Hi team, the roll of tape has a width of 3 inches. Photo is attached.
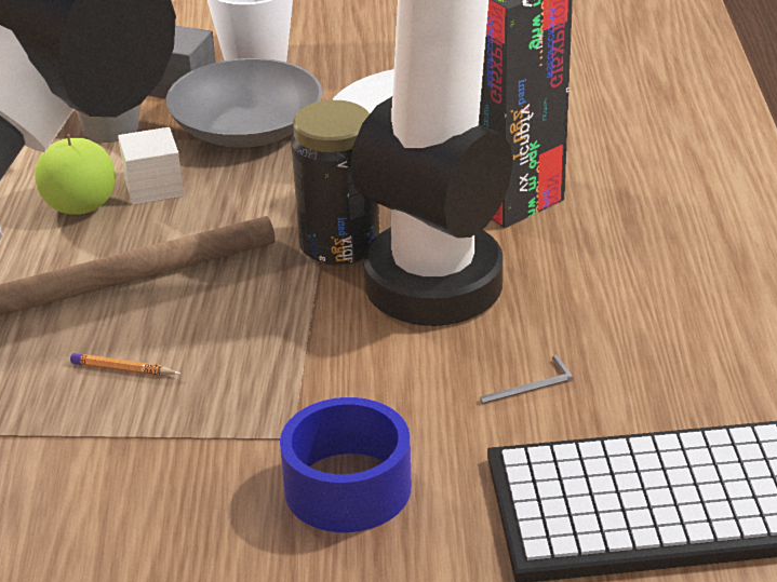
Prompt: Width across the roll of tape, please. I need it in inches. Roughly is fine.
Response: 3 inches

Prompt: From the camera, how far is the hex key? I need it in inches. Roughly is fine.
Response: 43 inches

